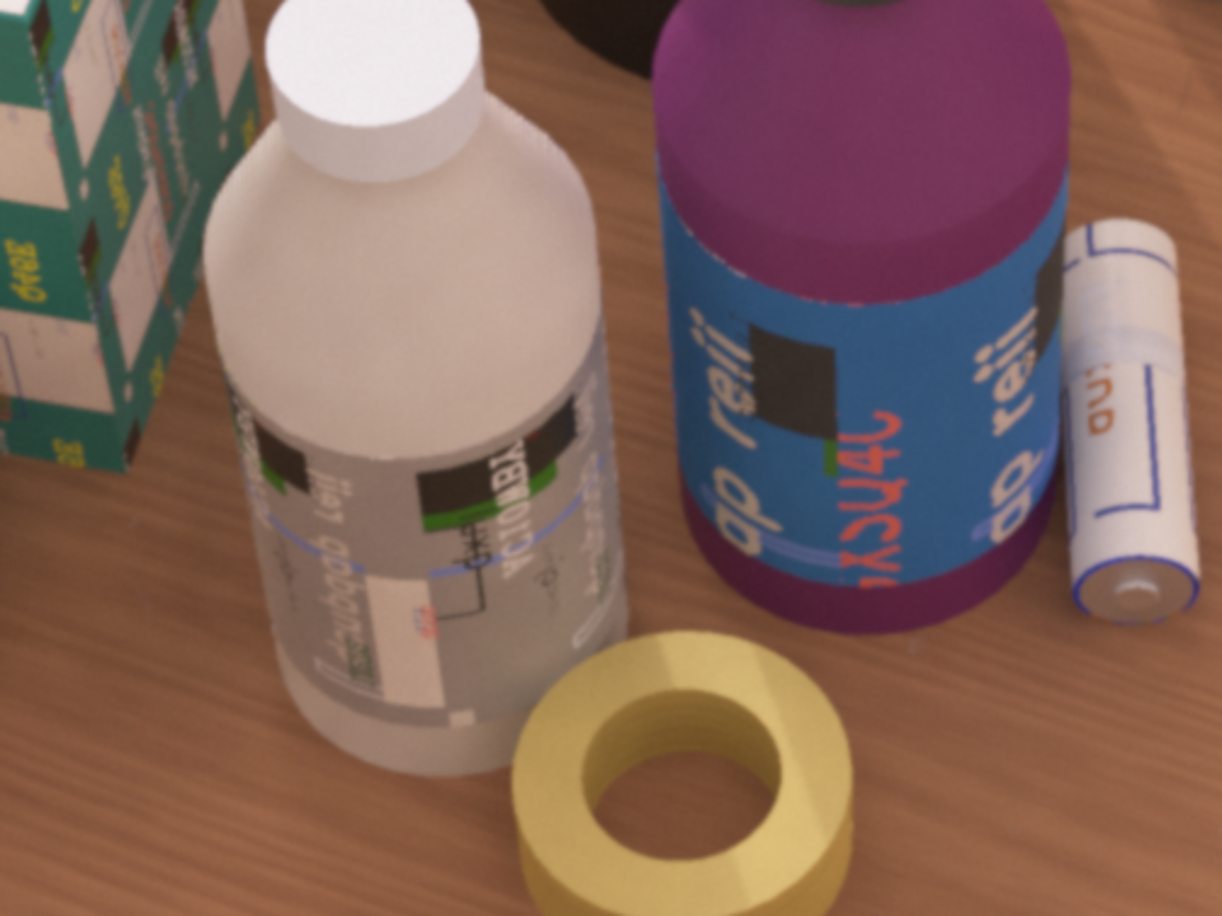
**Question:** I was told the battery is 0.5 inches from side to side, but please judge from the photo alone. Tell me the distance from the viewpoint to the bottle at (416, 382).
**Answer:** 28.2 inches.

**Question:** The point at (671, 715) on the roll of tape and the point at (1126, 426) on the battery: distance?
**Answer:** 3.6 inches.

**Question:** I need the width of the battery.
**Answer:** 0.8 inches.

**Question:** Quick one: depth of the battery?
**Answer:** 32.2 inches.

